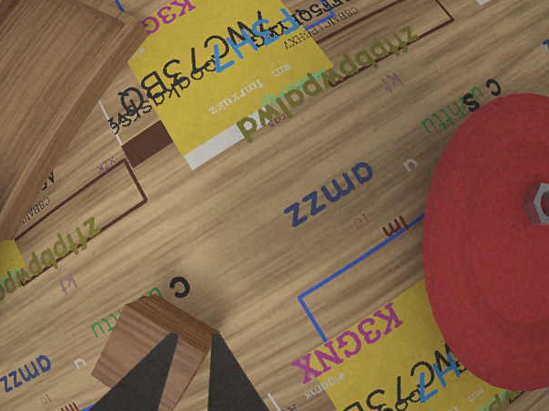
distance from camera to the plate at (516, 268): 6.2 in
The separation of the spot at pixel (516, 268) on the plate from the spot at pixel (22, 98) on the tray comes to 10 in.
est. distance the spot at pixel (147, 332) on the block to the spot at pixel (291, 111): 4.2 in
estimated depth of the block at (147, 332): 4.6 in
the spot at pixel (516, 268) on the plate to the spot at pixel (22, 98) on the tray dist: 10 in
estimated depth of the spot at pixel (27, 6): 6.5 in
